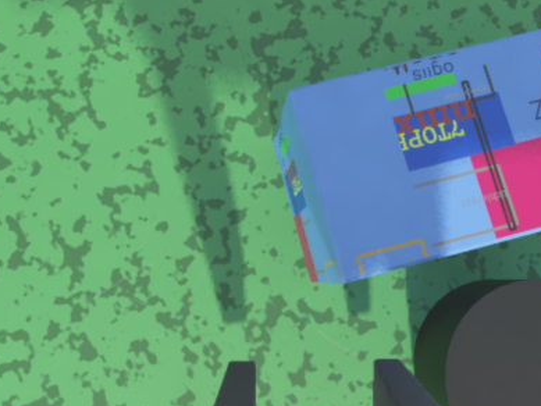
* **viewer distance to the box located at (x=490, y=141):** 12.1 centimeters
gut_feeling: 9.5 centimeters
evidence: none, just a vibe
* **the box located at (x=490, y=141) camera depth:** 12.1 centimeters
